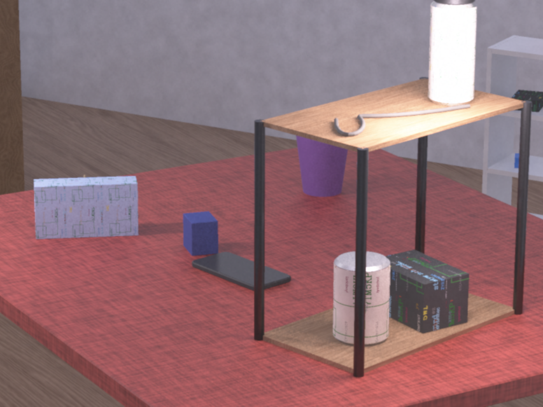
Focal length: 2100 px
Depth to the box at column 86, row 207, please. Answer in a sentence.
That's 3.2m.
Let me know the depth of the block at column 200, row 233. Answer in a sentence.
It's 3.12m away.
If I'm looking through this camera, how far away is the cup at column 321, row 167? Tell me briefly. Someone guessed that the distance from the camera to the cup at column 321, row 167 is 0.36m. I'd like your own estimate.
Roughly 3.39m from the viewpoint.
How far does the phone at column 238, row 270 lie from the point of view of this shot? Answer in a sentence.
I'd say 3.04m.
